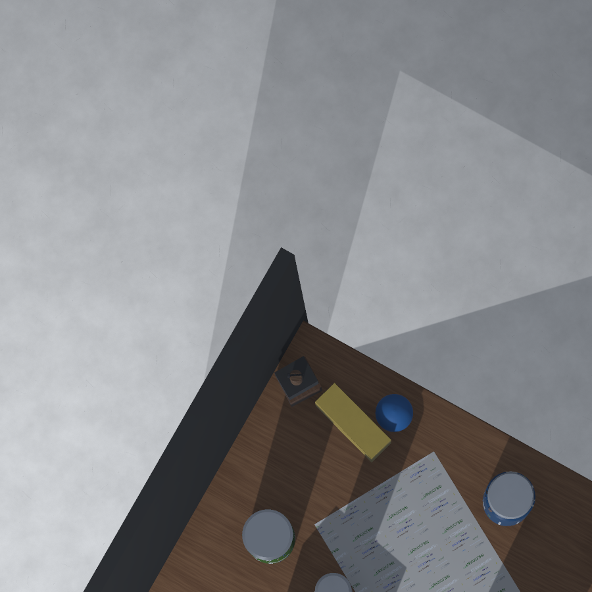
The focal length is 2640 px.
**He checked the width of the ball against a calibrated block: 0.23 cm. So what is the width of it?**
I think there's been a mix-up: it looks like 5 cm, not 0.23 cm.

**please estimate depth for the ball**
391 cm from the camera.

